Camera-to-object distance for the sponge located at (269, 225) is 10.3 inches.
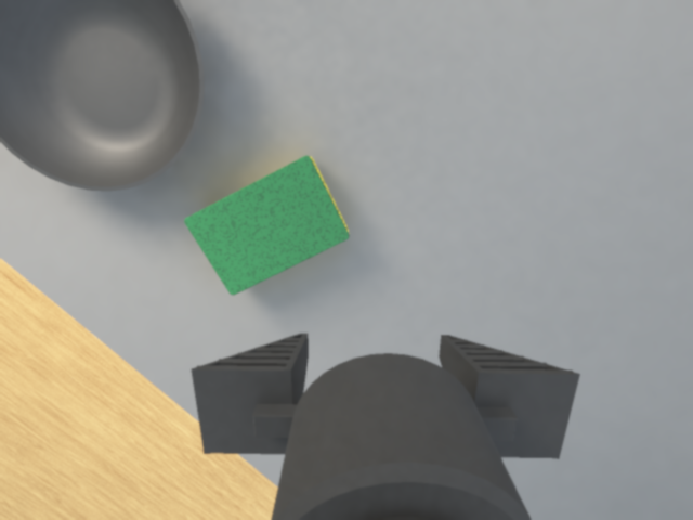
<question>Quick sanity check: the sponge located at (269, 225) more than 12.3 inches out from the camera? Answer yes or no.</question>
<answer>no</answer>
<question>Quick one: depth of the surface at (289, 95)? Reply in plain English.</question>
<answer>Depth: 10.5 inches.</answer>
